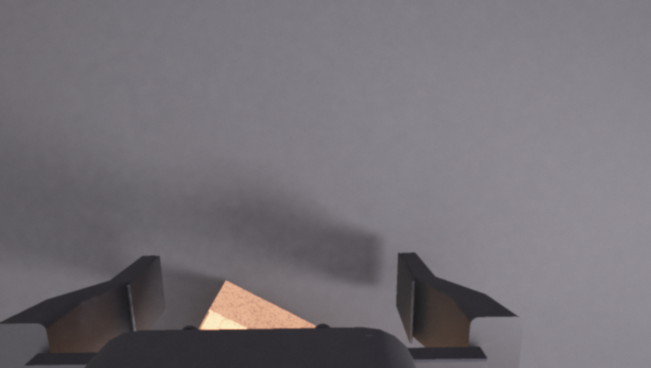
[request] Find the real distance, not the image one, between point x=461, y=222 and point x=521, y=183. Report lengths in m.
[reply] 0.028
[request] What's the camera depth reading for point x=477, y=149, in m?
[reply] 0.155
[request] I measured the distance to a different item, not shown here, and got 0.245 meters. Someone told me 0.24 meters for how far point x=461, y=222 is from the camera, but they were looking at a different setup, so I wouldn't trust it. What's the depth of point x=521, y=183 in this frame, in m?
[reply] 0.158
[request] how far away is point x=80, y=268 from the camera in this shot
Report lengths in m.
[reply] 0.174
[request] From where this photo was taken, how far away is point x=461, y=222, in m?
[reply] 0.163
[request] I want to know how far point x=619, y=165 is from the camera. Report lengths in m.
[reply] 0.155
